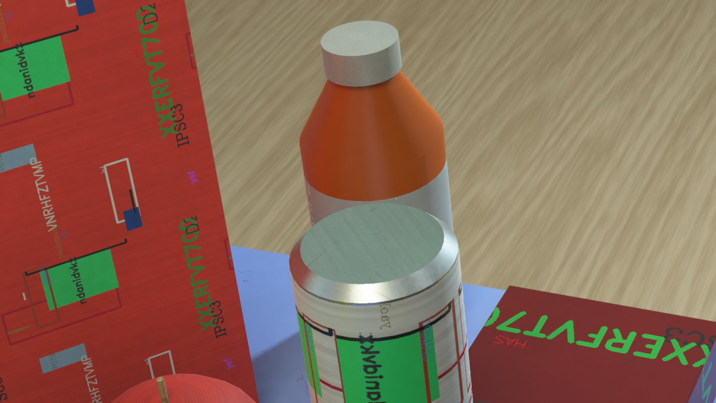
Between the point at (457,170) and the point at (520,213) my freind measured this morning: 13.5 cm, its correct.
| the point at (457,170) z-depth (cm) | 200.3 |
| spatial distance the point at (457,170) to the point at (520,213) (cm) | 13.5 |
